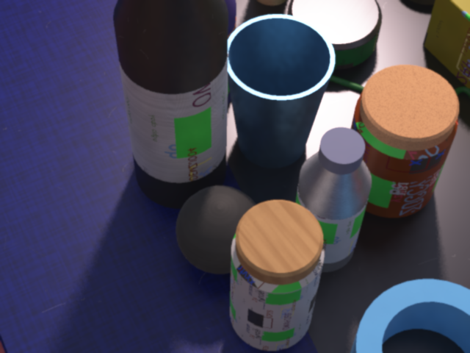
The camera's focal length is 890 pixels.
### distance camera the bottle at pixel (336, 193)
603 mm

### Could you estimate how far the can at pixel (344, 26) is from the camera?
782 mm

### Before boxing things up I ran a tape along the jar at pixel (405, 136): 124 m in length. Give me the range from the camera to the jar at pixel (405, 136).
627 mm

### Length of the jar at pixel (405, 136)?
Roughly 124 mm. The 124 m figure must have the wrong number or unit.

